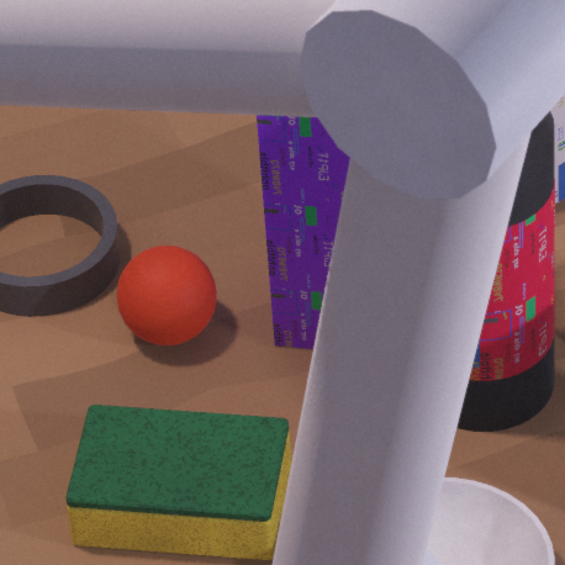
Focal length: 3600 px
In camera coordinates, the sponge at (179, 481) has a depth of 1.89 meters.
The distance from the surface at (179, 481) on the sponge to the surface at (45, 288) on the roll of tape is 0.18 meters.
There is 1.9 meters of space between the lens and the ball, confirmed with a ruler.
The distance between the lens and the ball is 1.9 meters.
